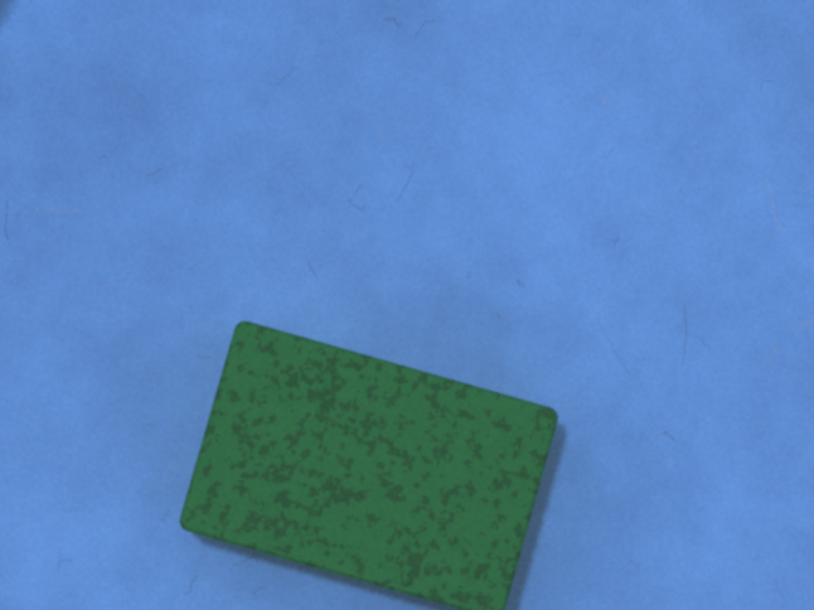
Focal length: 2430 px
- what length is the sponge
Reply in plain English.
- It's 10.3 cm long.
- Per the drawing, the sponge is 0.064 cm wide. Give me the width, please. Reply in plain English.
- That 0.064 cm doesn't fit this picture. I'd estimate 6.6 cm.
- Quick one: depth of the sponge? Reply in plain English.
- It's roughly 74.2 cm from the lens.
